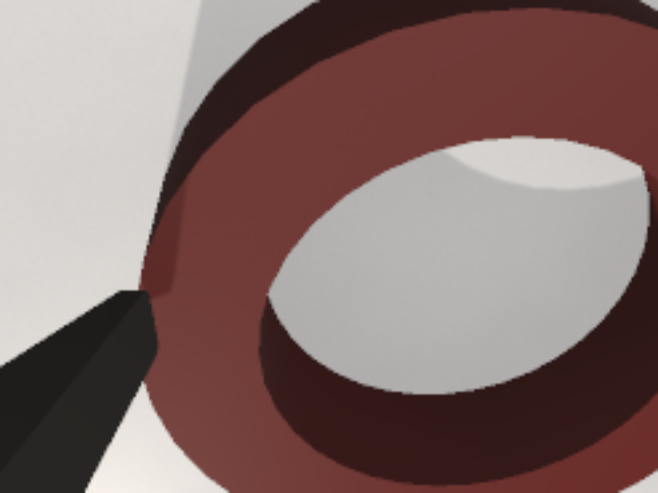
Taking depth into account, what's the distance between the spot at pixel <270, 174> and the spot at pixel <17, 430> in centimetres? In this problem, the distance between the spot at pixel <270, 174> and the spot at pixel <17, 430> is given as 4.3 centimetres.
4.3
